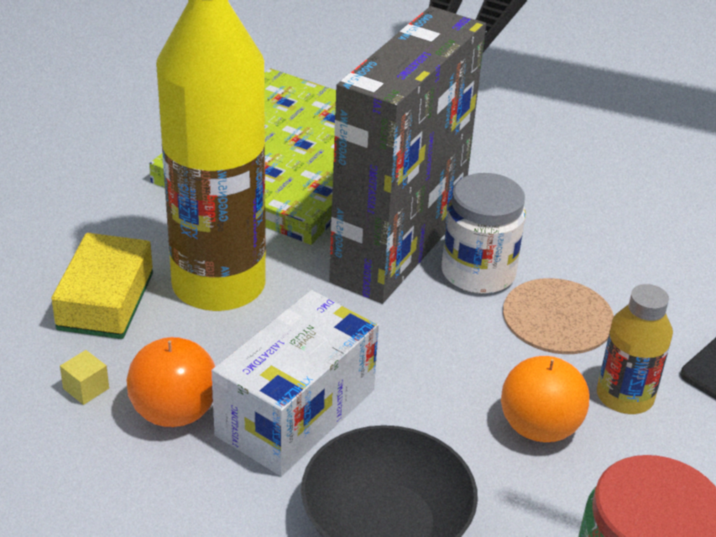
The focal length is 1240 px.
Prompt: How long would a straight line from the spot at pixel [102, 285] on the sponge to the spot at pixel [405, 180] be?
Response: 28cm

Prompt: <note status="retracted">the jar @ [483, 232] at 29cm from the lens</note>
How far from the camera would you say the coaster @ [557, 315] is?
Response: 113.5cm

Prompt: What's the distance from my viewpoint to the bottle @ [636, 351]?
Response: 100.3cm

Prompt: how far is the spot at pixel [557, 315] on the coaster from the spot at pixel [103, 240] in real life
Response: 42.1cm

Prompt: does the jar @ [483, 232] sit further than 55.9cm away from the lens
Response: yes

